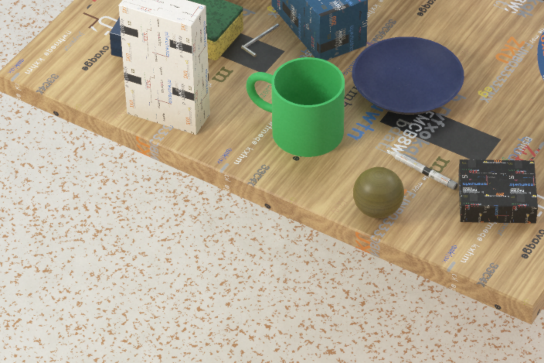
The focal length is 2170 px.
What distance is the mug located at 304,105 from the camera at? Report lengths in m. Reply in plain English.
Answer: About 2.43 m from the camera.
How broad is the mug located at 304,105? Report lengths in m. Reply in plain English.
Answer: Around 0.09 m across.
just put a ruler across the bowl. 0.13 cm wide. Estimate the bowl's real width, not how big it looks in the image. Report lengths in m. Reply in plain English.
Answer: Roughly 0.13 m. The 0.13 cm figure must have the wrong number or unit.
